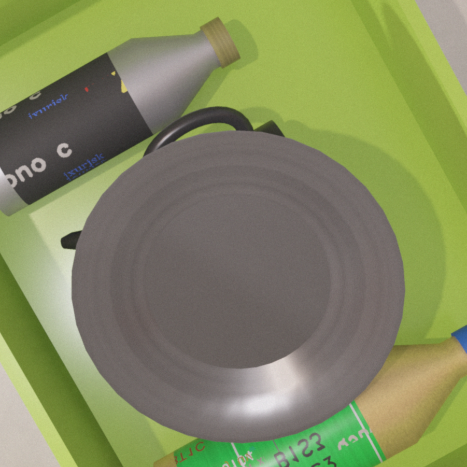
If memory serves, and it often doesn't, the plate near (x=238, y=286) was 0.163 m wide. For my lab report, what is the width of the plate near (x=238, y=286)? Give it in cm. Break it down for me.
Depth ~ 63.4 cm
Edge pixels: (71, 286), (405, 286)
Span in the image = 405 - 71 = 334 px
Focal length ~ 1100 px
Actual span = depth * span in the image / focal length = 63.4 * 334 / 1100 = 19.3 cm
